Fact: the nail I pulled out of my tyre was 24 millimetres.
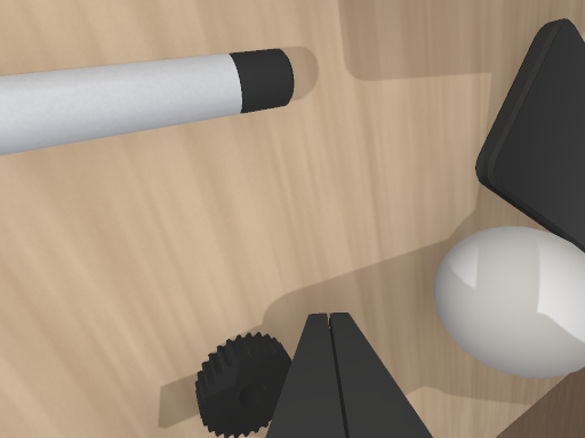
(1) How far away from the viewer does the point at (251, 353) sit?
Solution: 99 millimetres
